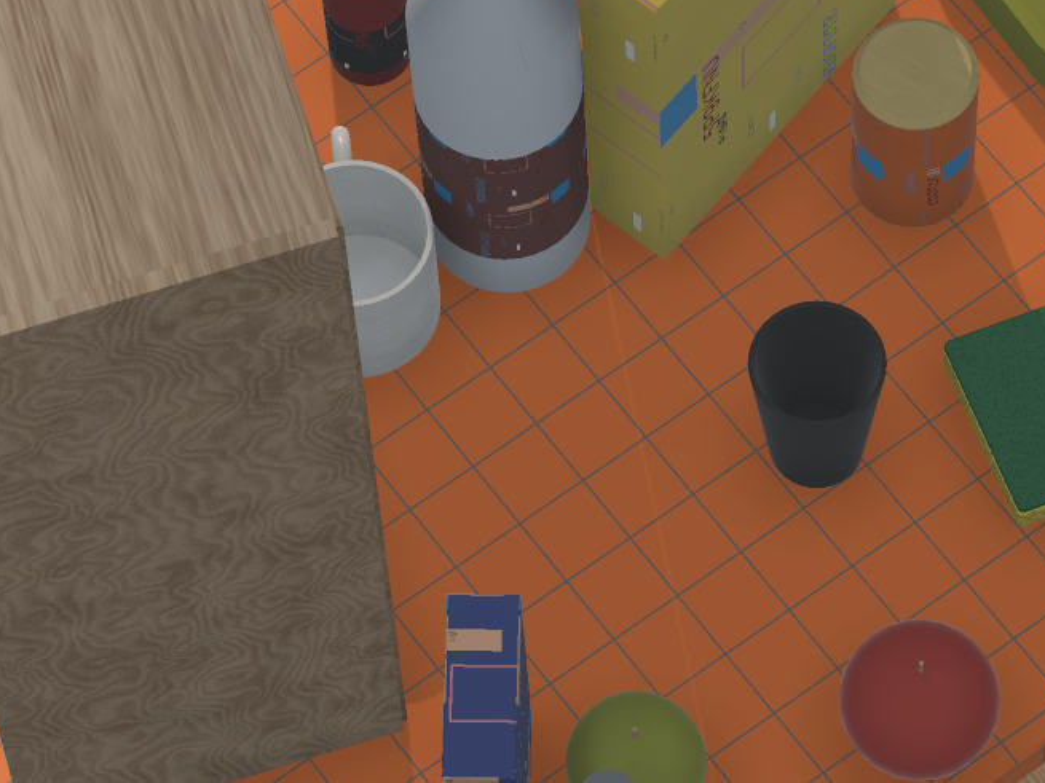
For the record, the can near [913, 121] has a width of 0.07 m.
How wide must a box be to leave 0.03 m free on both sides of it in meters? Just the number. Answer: 0.13
